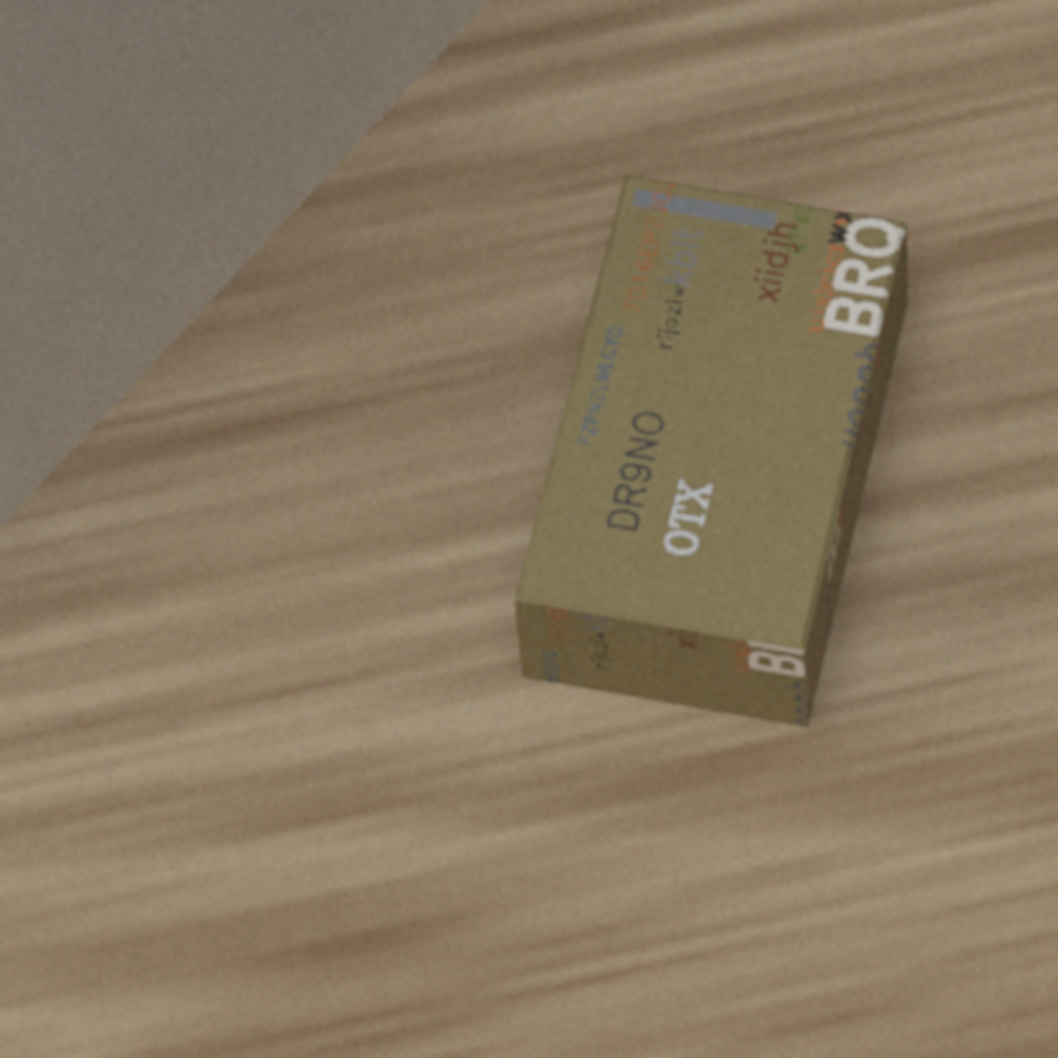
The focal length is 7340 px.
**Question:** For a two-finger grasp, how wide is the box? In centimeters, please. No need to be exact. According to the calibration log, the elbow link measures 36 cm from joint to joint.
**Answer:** 4 cm.

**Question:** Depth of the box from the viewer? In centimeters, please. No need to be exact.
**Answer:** 104 cm.

